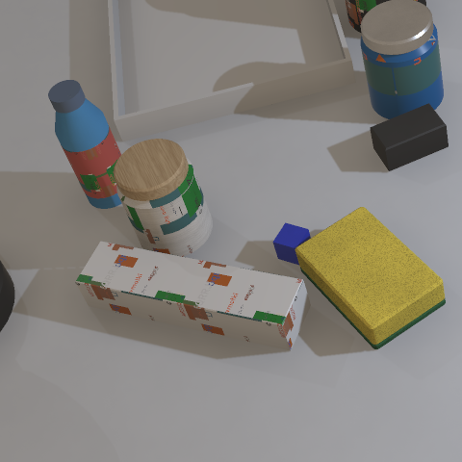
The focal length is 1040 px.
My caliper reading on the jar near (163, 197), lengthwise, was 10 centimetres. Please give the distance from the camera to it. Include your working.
Physical size = 10.0 cm, as given
Edges: (138, 144), (188, 253)
Size in the image = √((188 − 138)² + (253 − 144)²) = 120 px
Depth = focal length × physical size / size in the image = 1040 × 10.0 / 120 = 86.7 cm
